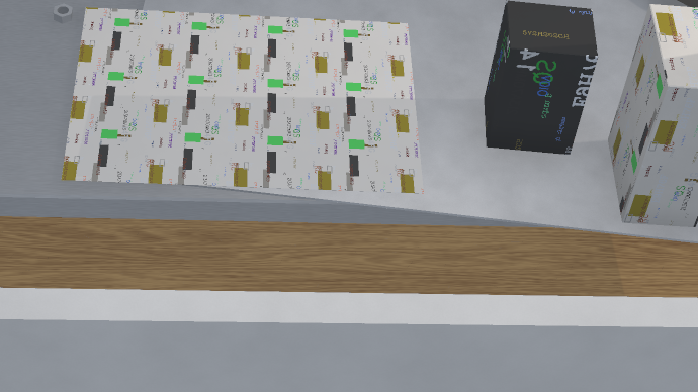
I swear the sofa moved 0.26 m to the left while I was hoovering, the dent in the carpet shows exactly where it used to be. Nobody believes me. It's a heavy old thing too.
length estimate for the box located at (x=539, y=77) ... 0.13 m
